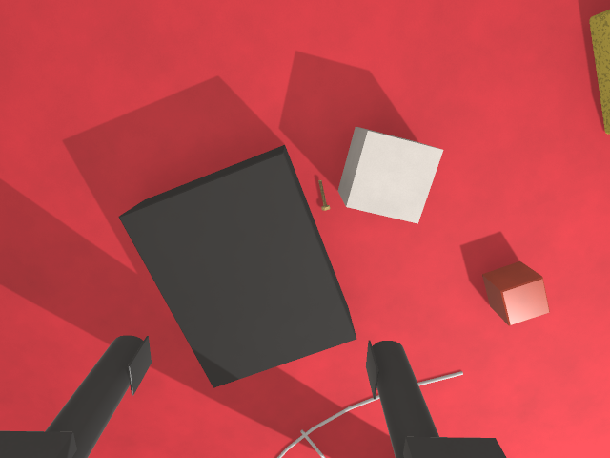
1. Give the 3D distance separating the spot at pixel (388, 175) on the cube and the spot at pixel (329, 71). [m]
0.098 m
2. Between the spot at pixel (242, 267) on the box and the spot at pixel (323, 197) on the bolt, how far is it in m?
0.091 m
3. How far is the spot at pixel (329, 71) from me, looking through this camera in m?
0.303 m
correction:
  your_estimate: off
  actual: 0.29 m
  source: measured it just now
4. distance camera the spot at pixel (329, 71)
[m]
0.29 m
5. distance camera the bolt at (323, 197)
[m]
0.315 m
